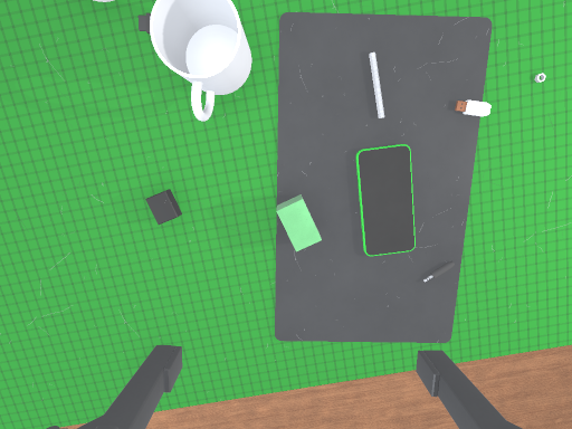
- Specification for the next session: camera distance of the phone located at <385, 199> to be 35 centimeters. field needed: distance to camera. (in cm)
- The camera depth at the phone located at <385, 199> is 45.4 centimeters.
